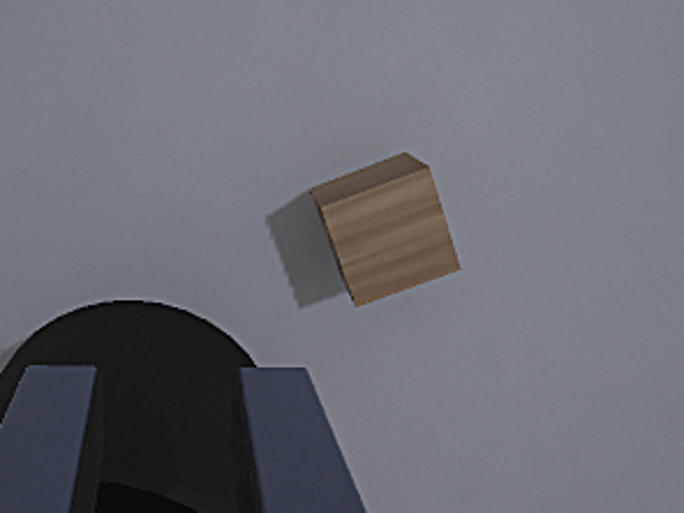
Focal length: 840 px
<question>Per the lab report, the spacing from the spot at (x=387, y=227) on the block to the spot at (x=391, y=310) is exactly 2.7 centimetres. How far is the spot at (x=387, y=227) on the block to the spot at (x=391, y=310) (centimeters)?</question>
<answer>2.7 centimetres.</answer>
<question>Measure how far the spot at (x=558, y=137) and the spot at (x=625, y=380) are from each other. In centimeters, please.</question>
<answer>About 4.9 centimetres.</answer>
